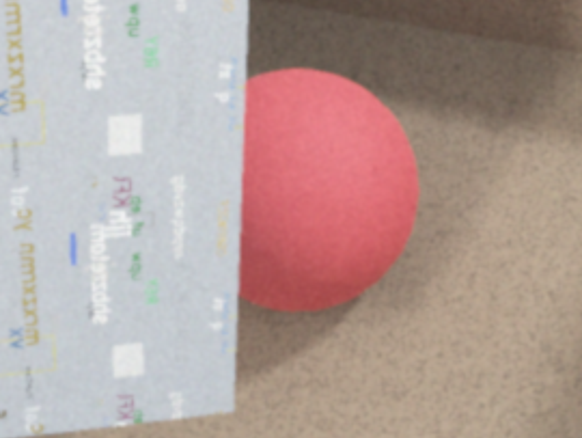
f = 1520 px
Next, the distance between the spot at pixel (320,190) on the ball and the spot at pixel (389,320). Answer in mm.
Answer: Roughly 58 mm.
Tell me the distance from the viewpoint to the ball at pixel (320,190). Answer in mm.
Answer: Roughly 388 mm.
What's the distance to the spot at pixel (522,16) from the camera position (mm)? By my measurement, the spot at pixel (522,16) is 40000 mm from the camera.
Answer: I think there's been a mix-up: it looks like 466 mm, not 40000 mm.
